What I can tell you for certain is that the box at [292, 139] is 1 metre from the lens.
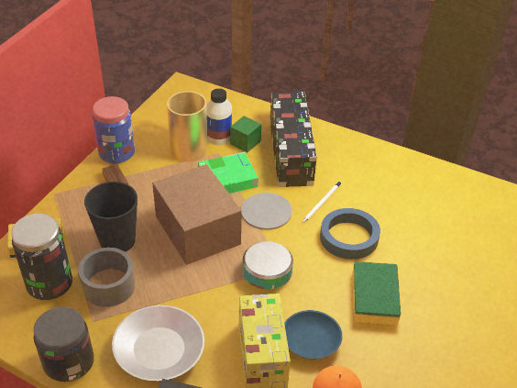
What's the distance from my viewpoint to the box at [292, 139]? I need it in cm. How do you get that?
Distance ≈ 100.0 cm (your figure)
Answer: 100.0 cm
